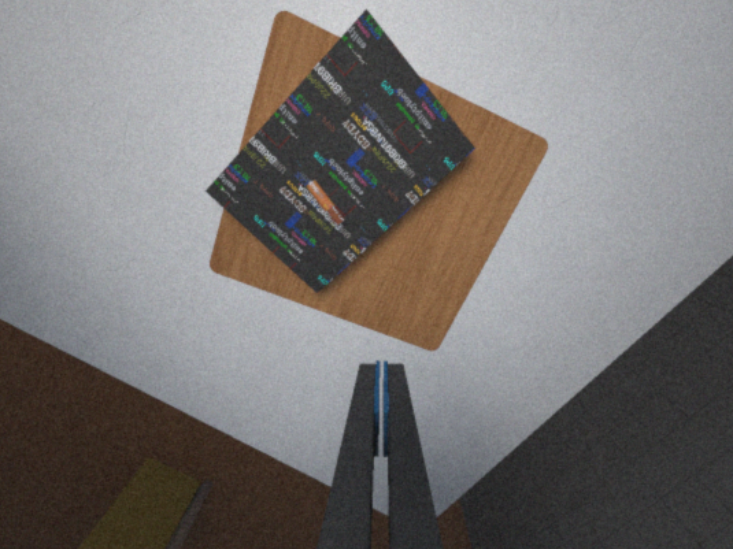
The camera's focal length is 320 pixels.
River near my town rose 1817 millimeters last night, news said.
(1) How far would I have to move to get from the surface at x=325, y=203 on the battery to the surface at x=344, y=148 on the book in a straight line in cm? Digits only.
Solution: 5.1
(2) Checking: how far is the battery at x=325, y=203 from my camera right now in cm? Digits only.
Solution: 28.5
